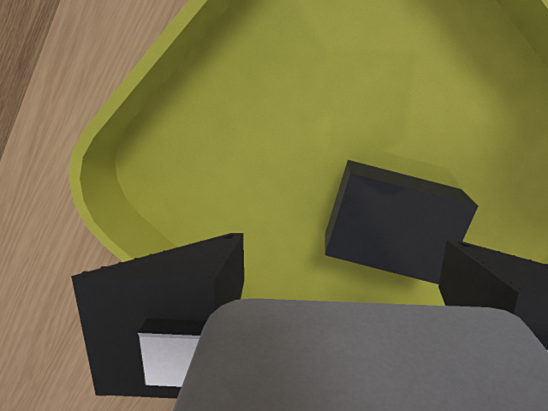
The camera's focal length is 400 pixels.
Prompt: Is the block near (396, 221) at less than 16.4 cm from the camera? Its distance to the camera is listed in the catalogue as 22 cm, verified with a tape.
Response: No.

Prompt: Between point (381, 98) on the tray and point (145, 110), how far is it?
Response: About 14 cm.

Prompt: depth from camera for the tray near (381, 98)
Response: About 22.6 cm.

